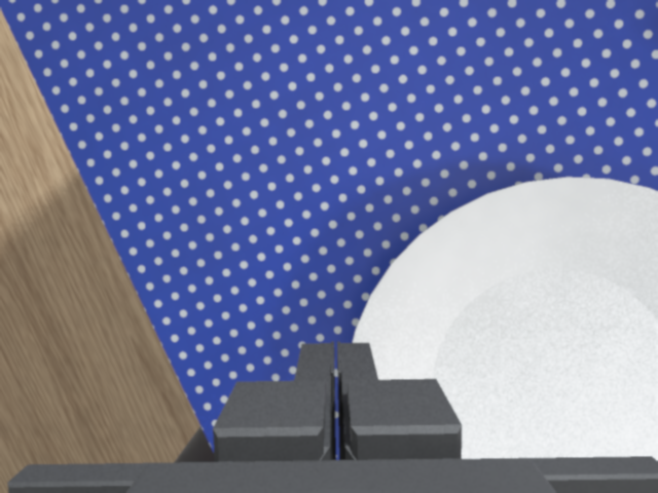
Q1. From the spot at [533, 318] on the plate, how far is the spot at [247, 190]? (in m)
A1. The distance is about 0.186m.

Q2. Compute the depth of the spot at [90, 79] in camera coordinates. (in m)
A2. I'd say 0.296m.

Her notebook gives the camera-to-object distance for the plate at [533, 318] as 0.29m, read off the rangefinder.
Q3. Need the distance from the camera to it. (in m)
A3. You said it's 0.29m.

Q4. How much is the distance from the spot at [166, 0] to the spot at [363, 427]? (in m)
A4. It comes to 0.295m.

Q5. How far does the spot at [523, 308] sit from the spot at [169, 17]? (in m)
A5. 0.275m

